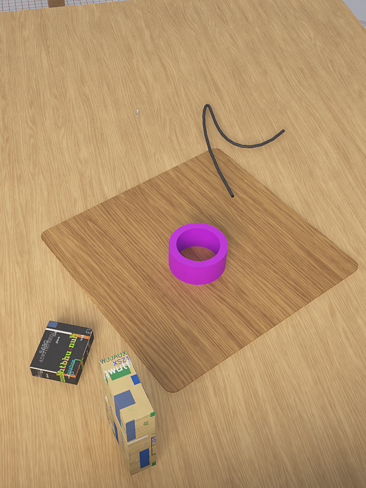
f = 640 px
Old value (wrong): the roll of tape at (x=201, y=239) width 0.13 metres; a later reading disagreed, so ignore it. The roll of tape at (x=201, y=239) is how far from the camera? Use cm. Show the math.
Actual size ≈ 9.8 cm
Edges: (168, 254), (226, 254)
Size in the image = 226 − 168 = 58 px
Distance from the camera = focal length × actual size / size in the image = 640 × 9.8 / 58 = 108.1 cm
